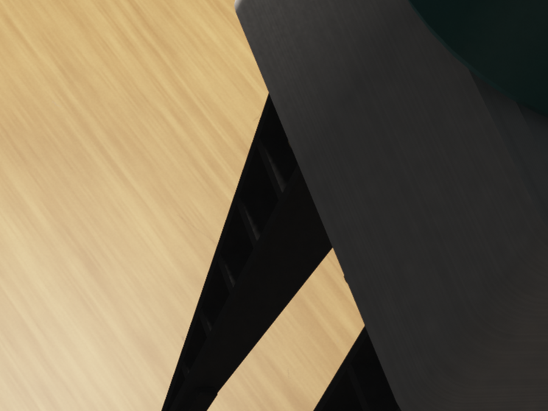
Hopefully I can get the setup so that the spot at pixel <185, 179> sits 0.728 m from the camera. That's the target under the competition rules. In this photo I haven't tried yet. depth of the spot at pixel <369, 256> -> Roughly 0.391 m from the viewpoint.
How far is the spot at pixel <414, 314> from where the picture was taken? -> The camera is 0.378 m from the spot at pixel <414, 314>.
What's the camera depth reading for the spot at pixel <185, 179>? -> It's roughly 0.914 m from the lens.
